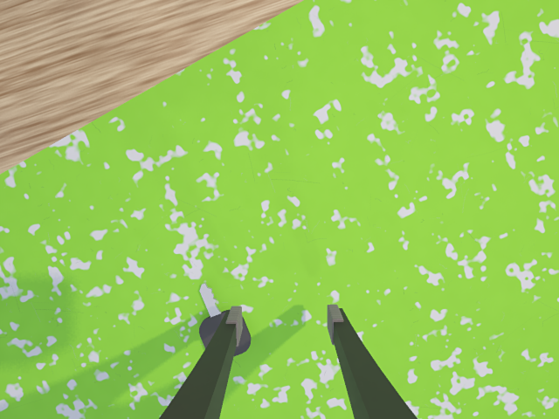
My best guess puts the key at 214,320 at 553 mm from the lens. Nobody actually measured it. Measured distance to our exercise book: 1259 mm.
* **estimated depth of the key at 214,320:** 188 mm.
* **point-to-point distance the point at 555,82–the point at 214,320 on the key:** 234 mm.
